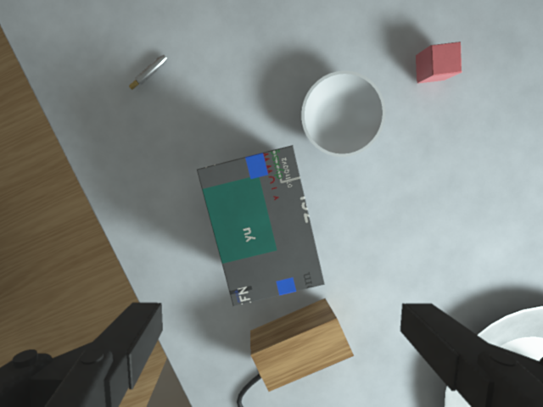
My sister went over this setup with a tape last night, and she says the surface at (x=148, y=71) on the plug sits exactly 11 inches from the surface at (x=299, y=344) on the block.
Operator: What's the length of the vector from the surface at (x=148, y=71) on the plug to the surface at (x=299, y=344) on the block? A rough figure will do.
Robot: 11 inches
